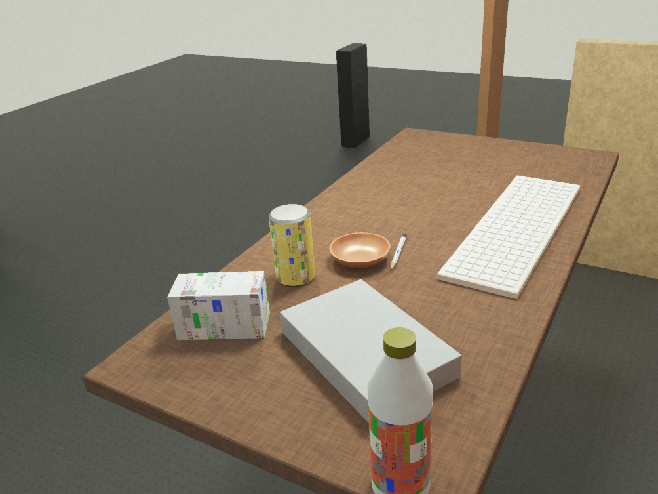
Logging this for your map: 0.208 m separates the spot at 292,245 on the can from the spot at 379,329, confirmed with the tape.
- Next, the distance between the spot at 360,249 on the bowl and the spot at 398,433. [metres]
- Approximately 0.524 m
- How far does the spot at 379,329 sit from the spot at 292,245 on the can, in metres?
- 0.208 m
